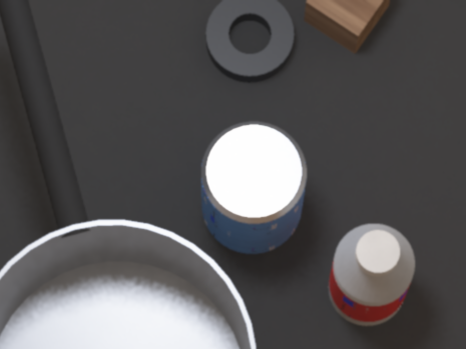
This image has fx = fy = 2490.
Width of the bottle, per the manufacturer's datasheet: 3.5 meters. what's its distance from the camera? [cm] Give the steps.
3.5 meters can't be right, so I'll go by the picture.
True size ≈ 5.5 cm
Endpoints: (333, 264), (409, 285)
Size in the image = √((409 − 333)² + (285 − 264)²) = 79 px
Distance = focal length × true size ÷ size in the image = 2490 × 5.5 ÷ 79 = 173.4 cm
